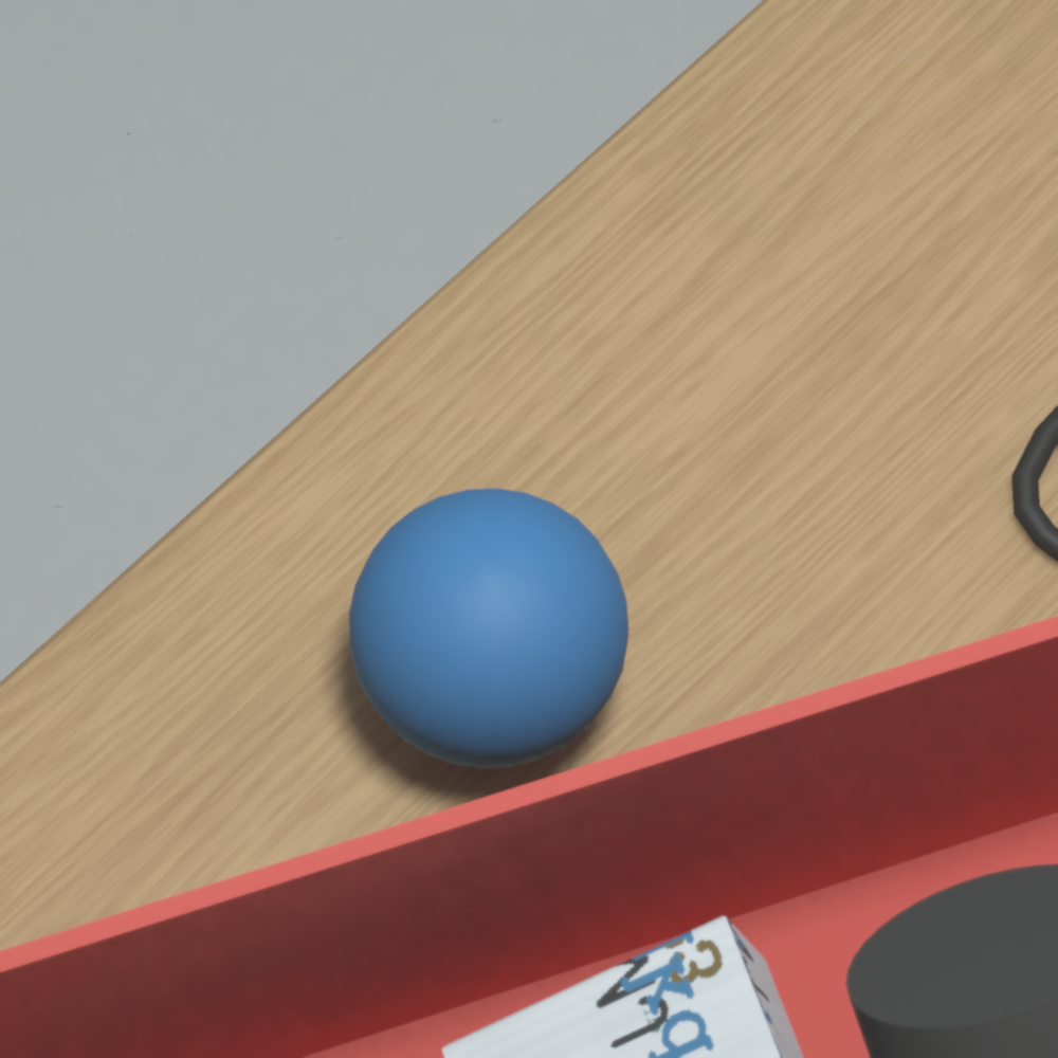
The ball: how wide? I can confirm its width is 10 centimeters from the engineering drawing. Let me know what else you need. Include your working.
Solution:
True span = 10.0 cm (from the question)
No estimate is needed, so the answer is 10.0 cm.
